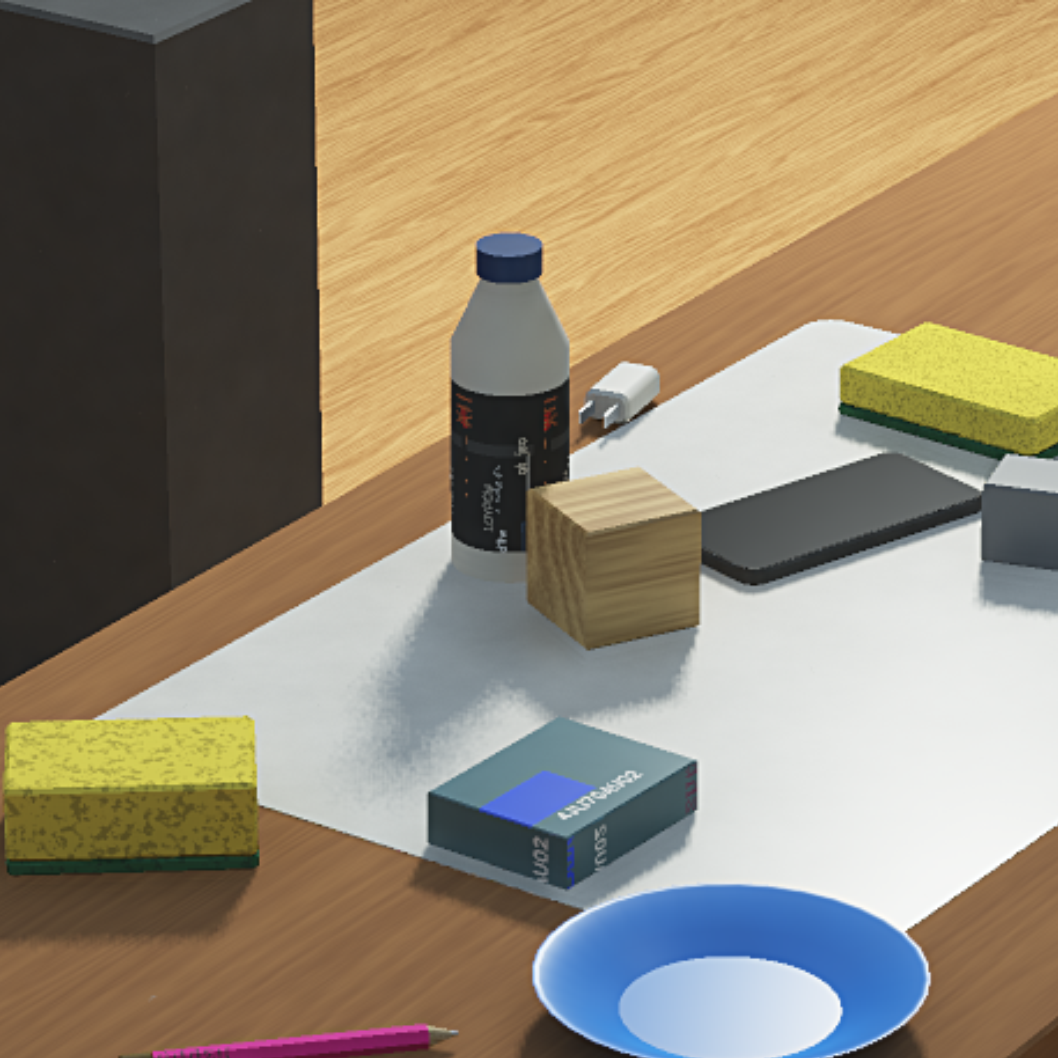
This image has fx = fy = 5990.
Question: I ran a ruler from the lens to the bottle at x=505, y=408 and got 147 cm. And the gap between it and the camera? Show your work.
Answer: Depth = 147.0 cm (your figure)
Answer: 147.0 cm
